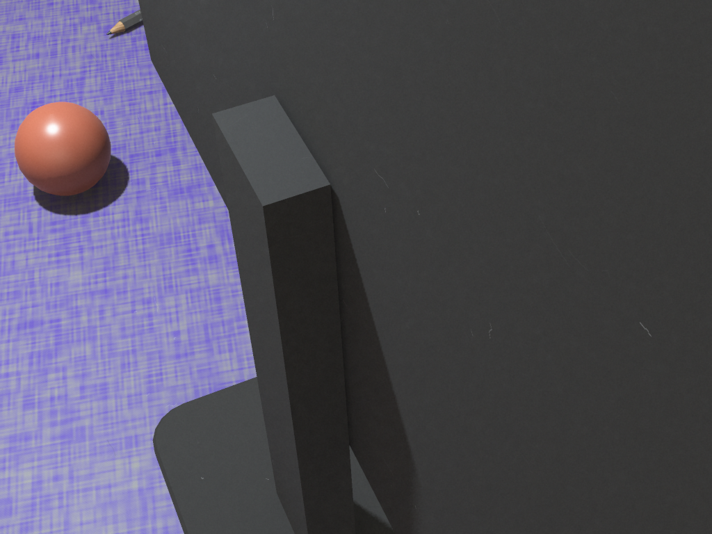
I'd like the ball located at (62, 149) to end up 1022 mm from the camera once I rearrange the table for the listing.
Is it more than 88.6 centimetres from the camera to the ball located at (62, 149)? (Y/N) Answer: N
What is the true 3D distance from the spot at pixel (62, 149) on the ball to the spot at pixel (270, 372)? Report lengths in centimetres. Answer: Straight-line distance, the spot at pixel (62, 149) on the ball to the spot at pixel (270, 372): 33.7 centimetres.
